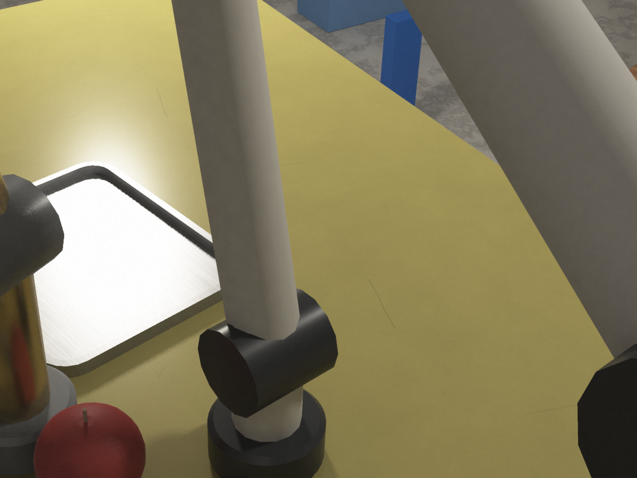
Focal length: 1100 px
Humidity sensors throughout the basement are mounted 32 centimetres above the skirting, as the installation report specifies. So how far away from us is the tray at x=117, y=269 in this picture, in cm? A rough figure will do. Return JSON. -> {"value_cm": 91}
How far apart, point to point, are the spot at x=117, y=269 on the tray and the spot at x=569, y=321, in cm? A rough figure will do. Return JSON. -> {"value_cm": 37}
